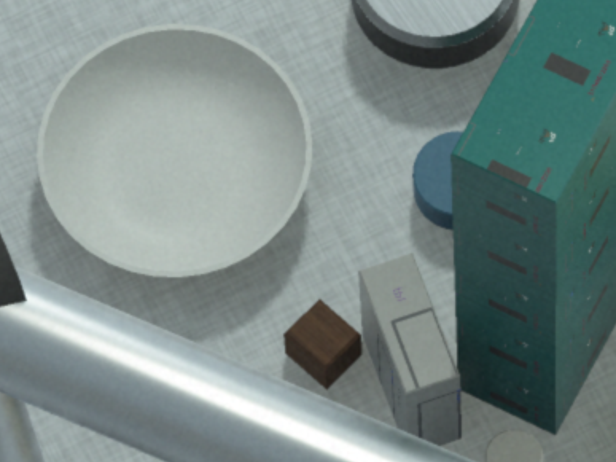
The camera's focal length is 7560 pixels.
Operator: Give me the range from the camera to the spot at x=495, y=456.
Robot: Its depth is about 3.64 m.
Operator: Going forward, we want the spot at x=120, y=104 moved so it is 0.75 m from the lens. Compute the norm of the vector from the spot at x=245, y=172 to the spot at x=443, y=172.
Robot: Roughly 0.1 m.
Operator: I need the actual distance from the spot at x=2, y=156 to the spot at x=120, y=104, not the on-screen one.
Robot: Just about 0.06 m.
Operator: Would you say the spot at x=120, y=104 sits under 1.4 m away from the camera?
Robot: no
